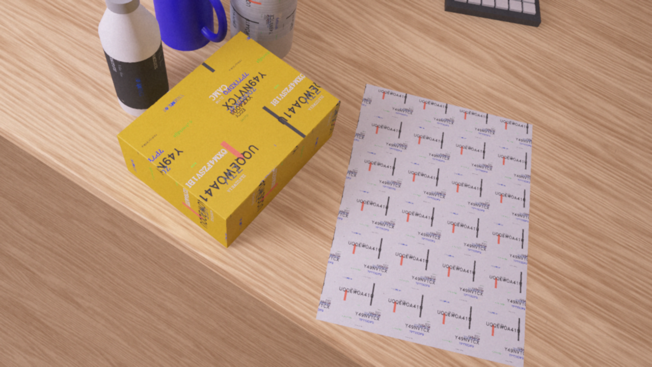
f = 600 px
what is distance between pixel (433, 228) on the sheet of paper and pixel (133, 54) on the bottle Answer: About 13.9 inches.
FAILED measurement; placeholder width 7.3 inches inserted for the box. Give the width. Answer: About 7.5 inches.
